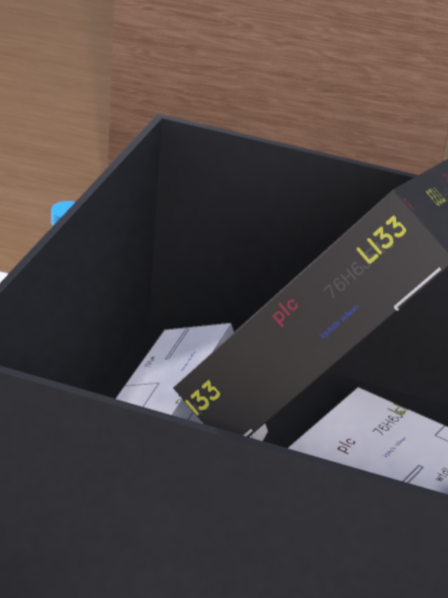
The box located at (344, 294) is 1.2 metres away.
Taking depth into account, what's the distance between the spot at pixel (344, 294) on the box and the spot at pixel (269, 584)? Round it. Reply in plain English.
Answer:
Straight line: 0.27 metres.
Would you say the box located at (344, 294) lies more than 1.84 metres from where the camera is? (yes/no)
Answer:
No
